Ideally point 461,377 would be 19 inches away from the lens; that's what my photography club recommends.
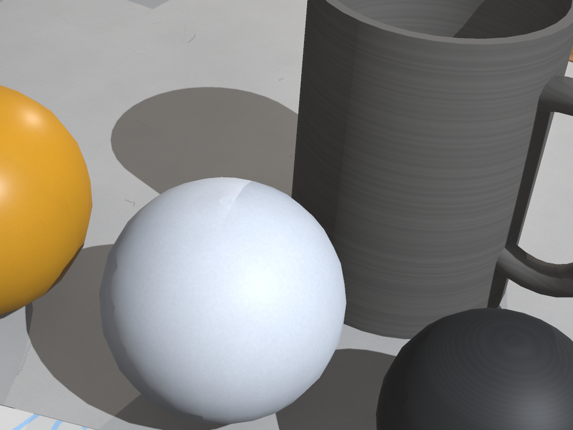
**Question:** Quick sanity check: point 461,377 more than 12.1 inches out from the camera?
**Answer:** no

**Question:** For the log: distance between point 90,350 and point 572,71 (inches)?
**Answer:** 10.8

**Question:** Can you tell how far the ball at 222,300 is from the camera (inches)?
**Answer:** 8.8

